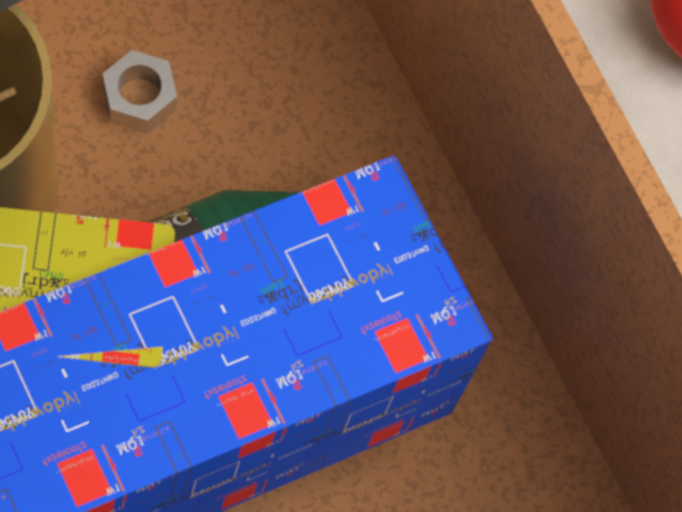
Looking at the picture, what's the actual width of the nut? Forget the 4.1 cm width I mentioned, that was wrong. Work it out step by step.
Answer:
Depth ~ 94.1 cm
Edge pixels: (106, 99), (173, 85)
Size in the image = sqrt((173 - 106)**2 + (99 - 85)**2) = 68 px
Focal length ~ 2500 px
Physical size = depth * size in the image / focal length = 94.1 * 68 / 2500 = 2.6 cm
